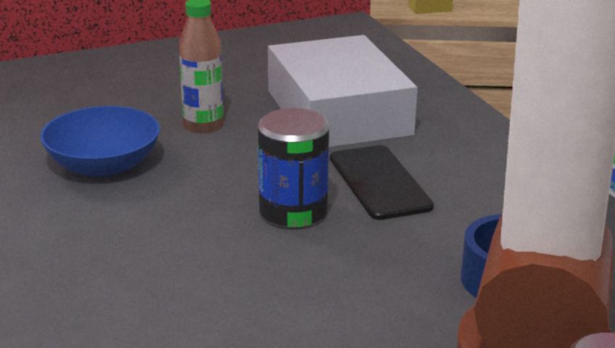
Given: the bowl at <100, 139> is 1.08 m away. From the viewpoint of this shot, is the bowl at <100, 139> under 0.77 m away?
no
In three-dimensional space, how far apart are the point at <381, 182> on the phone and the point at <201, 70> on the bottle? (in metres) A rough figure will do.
0.23 m
